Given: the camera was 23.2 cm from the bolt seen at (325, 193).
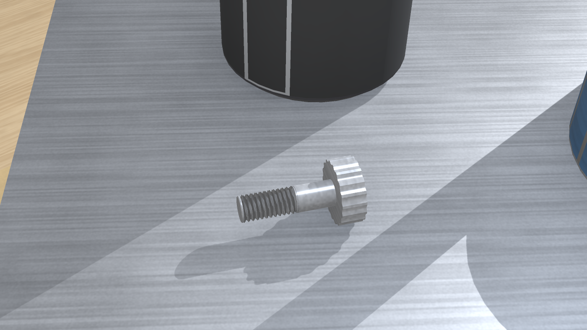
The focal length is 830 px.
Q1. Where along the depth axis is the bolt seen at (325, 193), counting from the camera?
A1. 23.2 cm

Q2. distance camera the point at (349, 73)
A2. 26.9 cm

